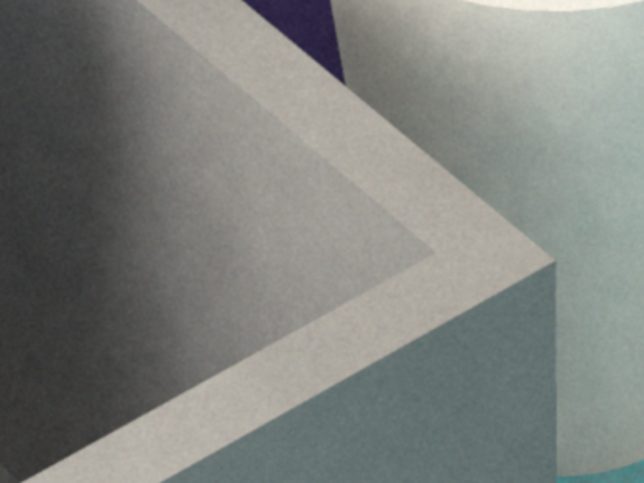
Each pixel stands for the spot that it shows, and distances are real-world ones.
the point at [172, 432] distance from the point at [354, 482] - 2.9 centimeters
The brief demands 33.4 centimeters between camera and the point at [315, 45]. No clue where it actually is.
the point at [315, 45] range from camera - 89.6 centimeters
